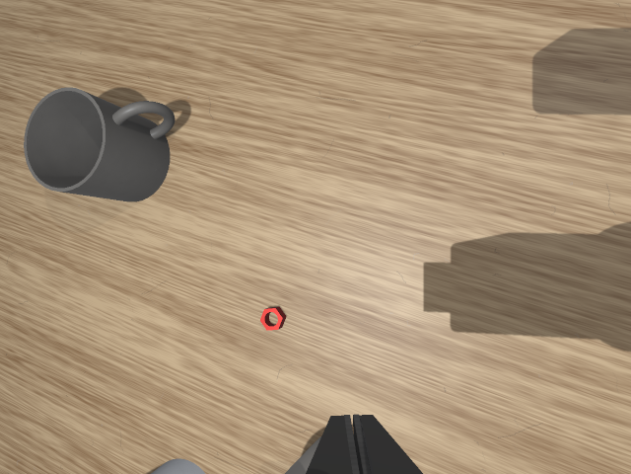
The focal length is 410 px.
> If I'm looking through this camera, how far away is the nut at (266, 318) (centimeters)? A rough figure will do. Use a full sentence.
The nut at (266, 318) sits 38 cm from the camera.
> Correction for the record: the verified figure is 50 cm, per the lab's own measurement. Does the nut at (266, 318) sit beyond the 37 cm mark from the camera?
yes
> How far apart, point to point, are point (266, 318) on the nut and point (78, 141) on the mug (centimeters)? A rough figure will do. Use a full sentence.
Measured point to point, point (266, 318) on the nut and point (78, 141) on the mug are 34 cm apart.
